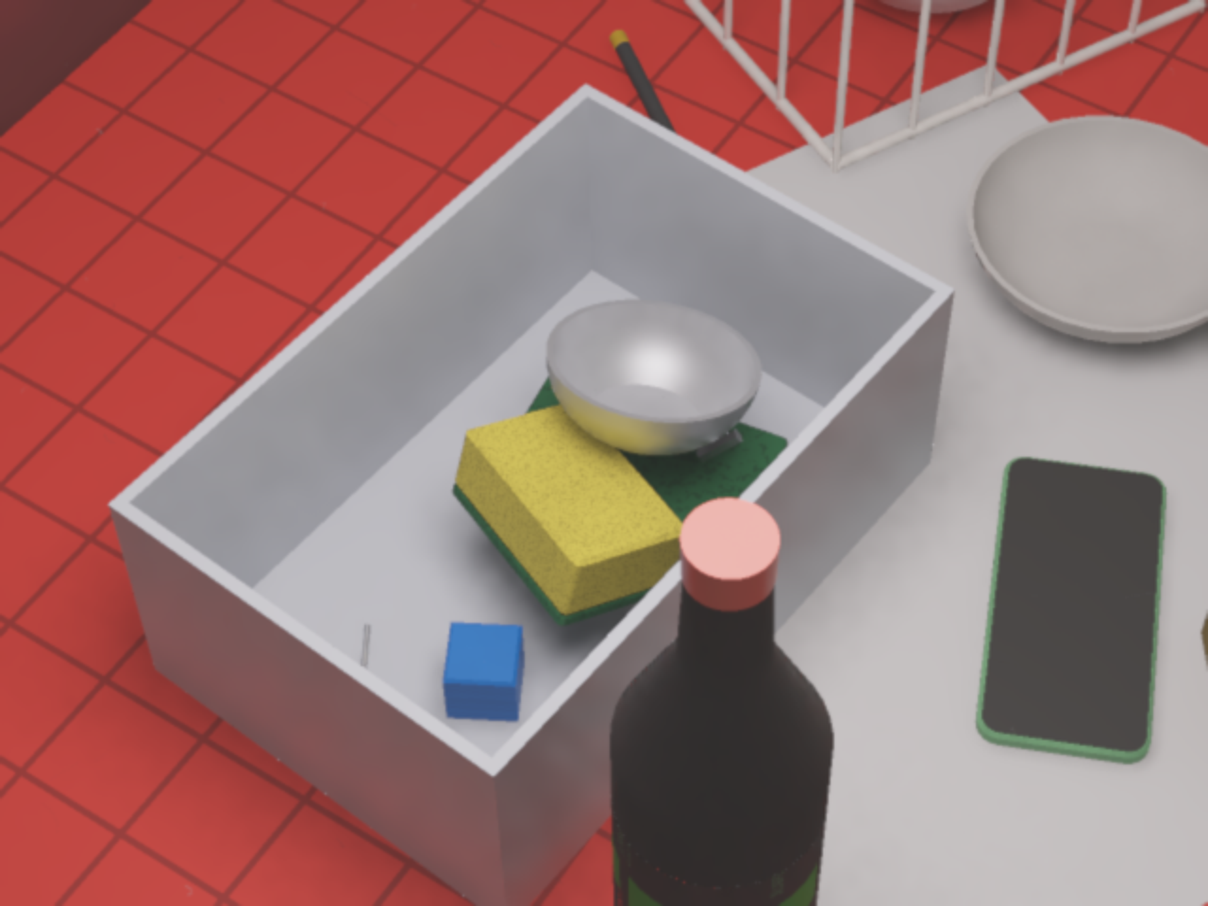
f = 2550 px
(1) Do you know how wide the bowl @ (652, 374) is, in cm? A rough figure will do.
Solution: 9
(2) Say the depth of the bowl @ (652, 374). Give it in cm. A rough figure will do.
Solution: 112
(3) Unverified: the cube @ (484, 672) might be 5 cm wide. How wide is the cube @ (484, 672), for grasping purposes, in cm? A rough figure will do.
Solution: 3
